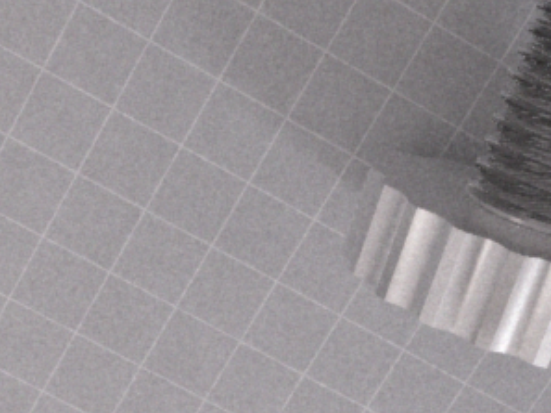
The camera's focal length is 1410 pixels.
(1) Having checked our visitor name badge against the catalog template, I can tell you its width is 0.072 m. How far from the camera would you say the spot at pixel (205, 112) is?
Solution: 0.23 m.
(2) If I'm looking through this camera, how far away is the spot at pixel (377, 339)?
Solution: 0.24 m.
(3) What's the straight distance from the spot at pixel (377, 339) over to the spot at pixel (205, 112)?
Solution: 0.05 m.
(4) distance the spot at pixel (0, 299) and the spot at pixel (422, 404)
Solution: 0.07 m.
